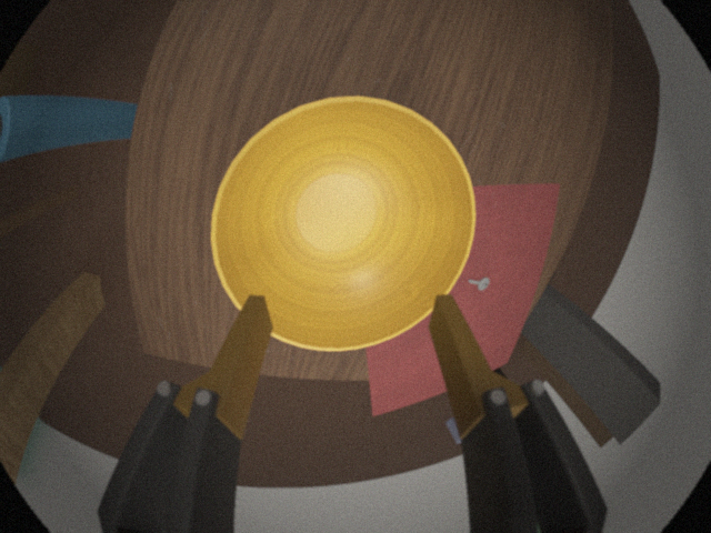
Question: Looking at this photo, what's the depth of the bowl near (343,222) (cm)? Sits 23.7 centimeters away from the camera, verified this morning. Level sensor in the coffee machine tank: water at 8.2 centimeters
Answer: 23.7

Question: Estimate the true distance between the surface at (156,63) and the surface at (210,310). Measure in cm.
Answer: 26.4

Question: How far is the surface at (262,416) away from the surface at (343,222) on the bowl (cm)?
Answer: 204.4

